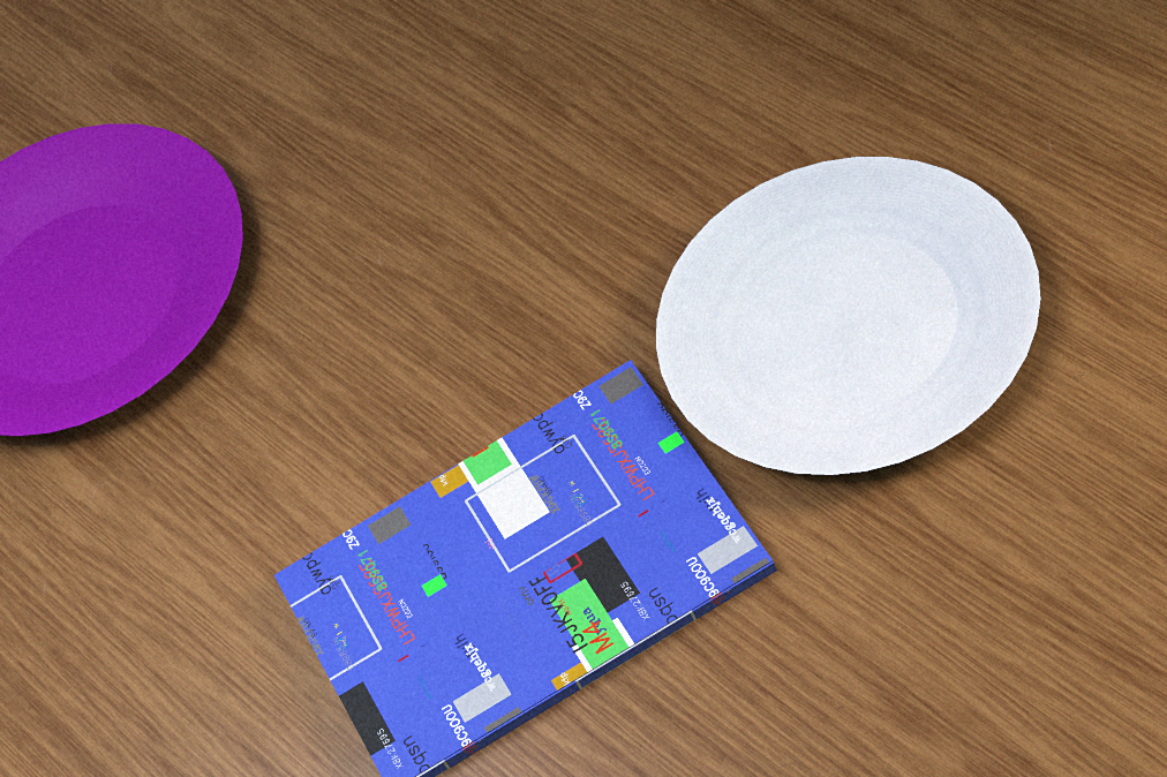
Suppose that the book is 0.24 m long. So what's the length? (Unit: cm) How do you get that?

Real span = 24.0 cm (given)
Answer: 24.0 cm
